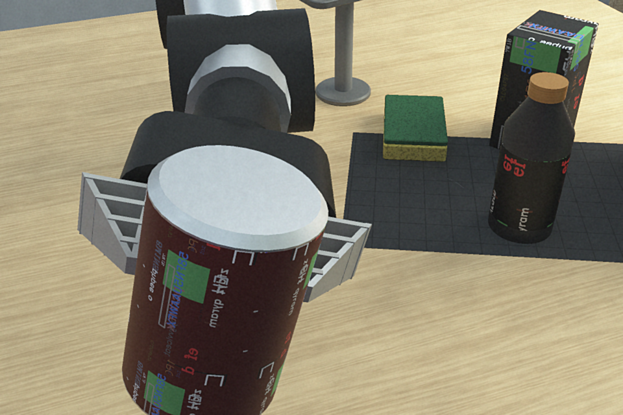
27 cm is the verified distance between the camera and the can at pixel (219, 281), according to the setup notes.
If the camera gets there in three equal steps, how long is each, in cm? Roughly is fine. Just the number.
9
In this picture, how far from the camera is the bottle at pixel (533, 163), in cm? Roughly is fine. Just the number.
60
